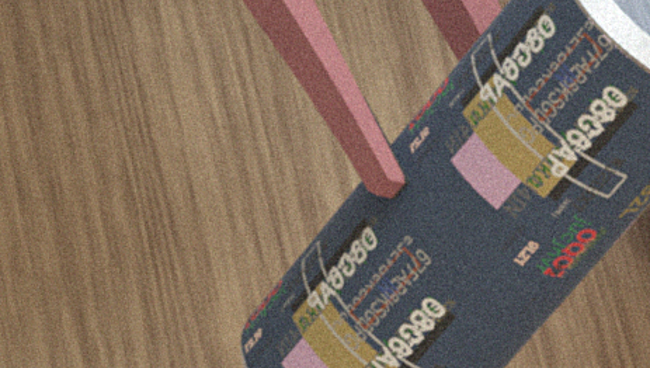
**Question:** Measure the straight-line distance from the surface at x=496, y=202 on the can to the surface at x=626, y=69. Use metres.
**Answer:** 0.044

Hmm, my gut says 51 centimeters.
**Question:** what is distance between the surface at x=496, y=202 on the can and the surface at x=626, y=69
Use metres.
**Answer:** 0.044

